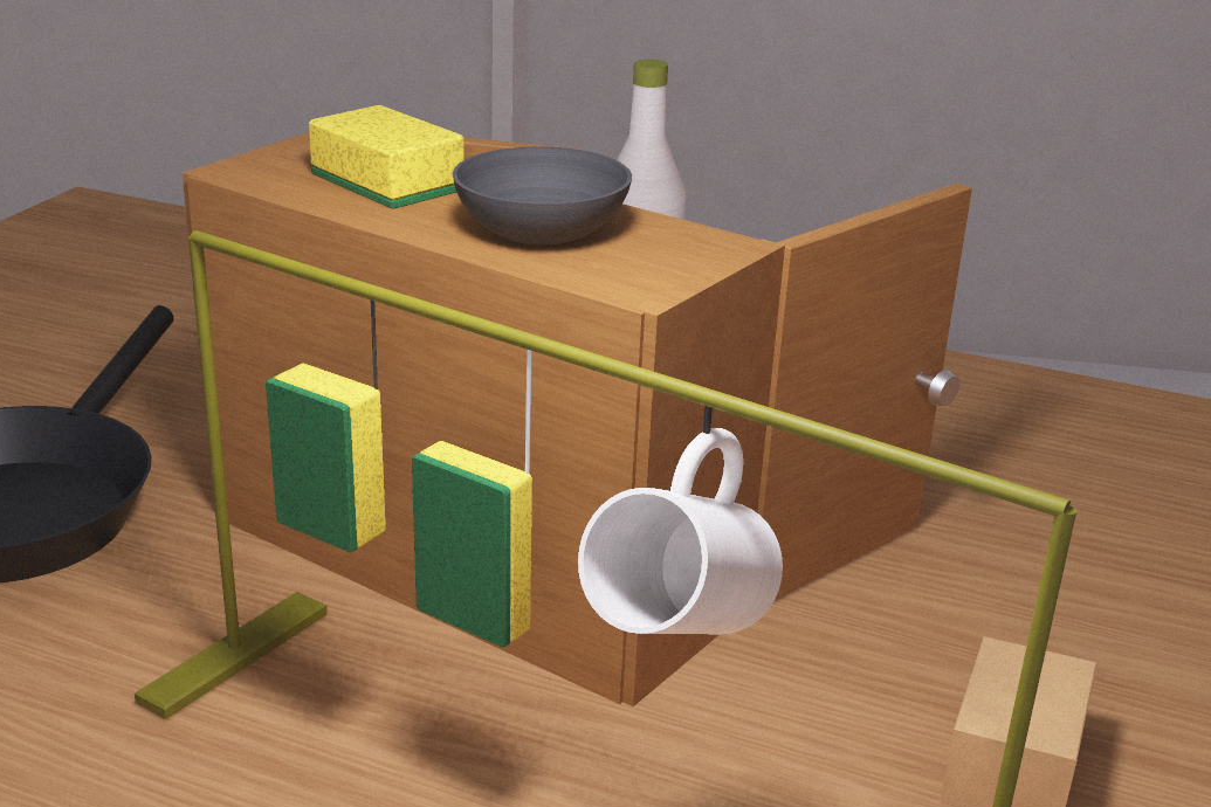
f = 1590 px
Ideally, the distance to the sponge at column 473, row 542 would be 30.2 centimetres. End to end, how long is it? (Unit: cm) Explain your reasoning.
Depth: about 90.9 cm
Edges: (472, 453), (472, 633)
Span in the image = 633 - 453 = 180 px
True span = depth * span in the image / focal length = 90.9 * 180 / 1590 = 10.3 cm
